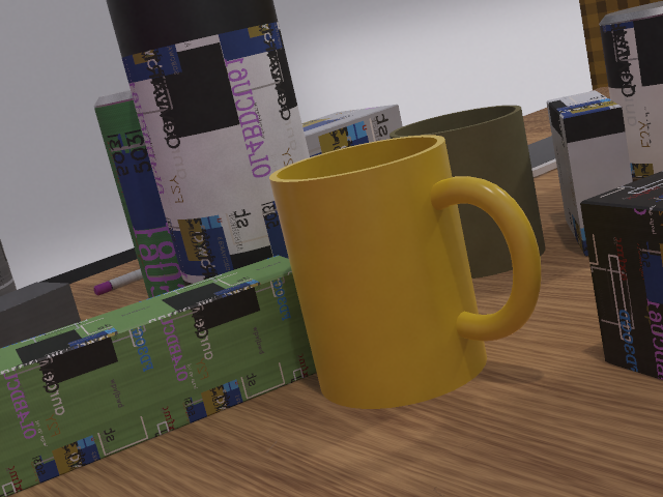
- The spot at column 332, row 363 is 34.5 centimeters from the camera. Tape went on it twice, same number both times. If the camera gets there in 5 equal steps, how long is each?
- 6.9 centimeters.
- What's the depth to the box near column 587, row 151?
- 44.6 centimeters.
